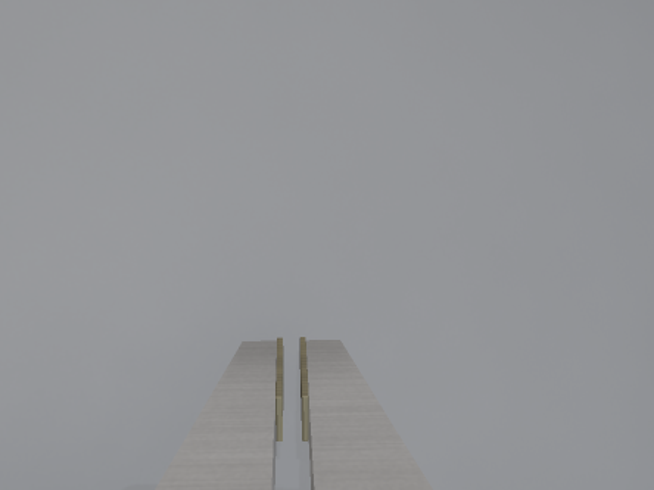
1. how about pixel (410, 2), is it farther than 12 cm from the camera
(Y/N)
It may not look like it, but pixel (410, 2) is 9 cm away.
N
